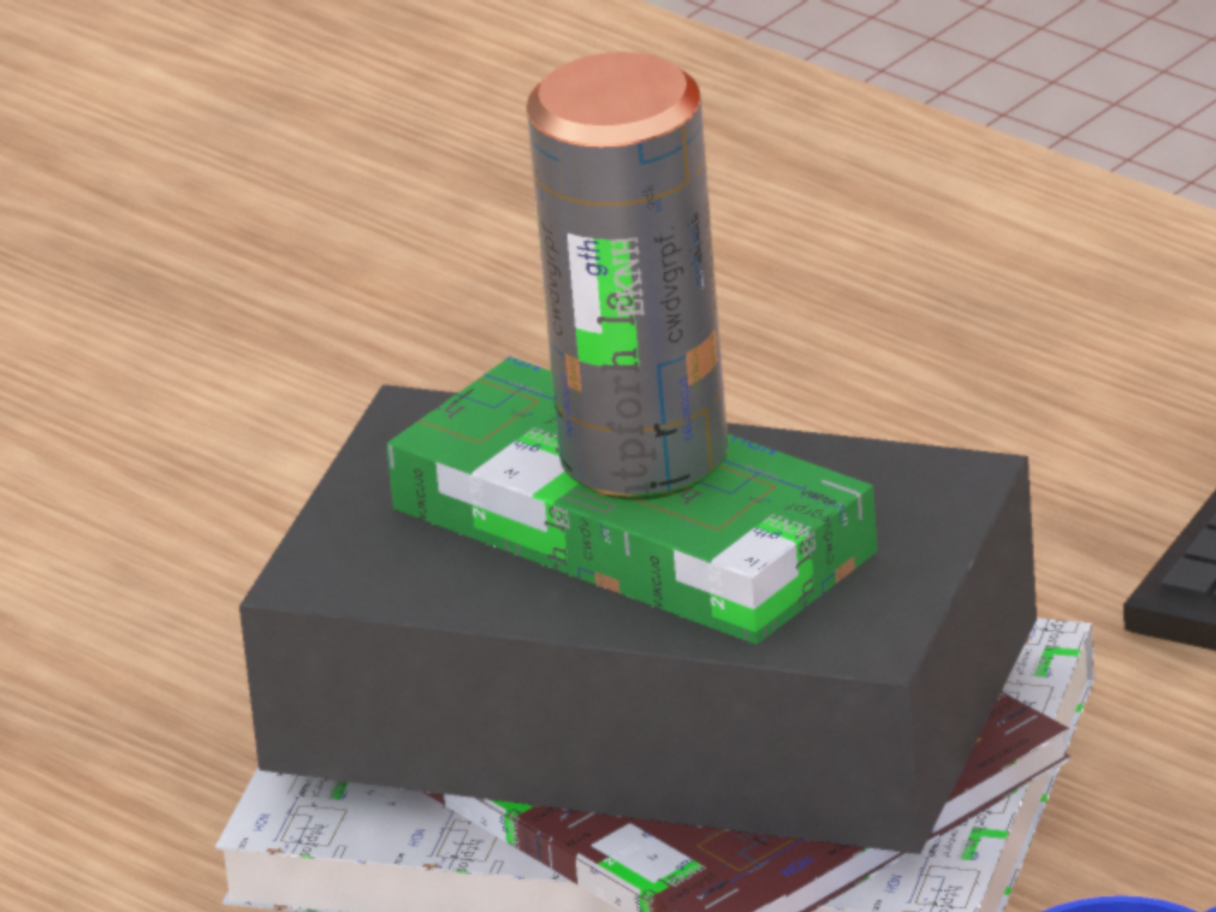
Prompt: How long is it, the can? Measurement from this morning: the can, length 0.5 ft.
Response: 0.5 ft

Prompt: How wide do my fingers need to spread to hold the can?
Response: 0.2 ft

